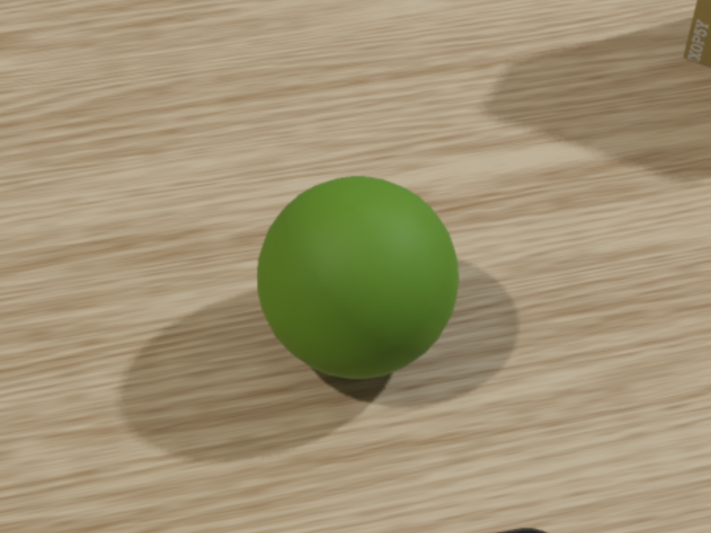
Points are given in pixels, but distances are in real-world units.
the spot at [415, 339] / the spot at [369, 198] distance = 4 centimetres
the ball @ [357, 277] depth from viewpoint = 41.8 centimetres
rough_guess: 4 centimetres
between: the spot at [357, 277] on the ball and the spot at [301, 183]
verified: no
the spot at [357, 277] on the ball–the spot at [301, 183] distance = 9.6 centimetres
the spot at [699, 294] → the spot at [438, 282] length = 9.8 centimetres
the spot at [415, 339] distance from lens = 42.9 centimetres
